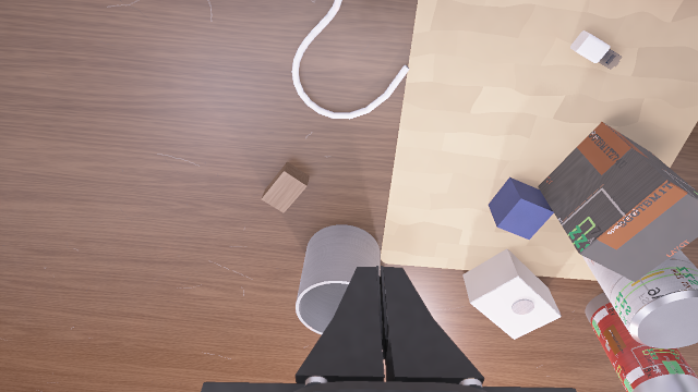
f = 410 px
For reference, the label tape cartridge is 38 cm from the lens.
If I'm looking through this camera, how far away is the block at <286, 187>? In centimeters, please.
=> 39.2 cm
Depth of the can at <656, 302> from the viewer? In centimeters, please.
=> 32.9 cm
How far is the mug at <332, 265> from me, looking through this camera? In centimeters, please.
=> 38.7 cm
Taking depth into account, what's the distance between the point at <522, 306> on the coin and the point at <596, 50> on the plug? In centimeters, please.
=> 25.7 cm
